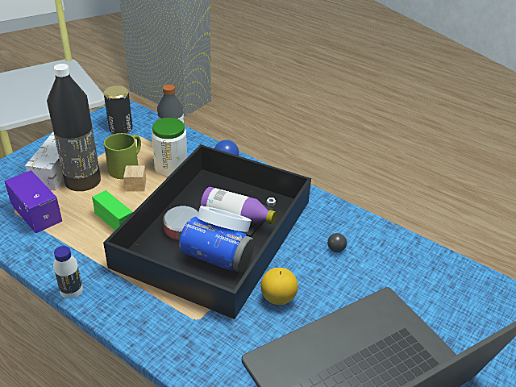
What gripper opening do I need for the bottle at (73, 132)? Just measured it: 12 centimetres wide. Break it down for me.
Real span ≈ 12.0 cm (from the question)
So the width is 12.0 cm.
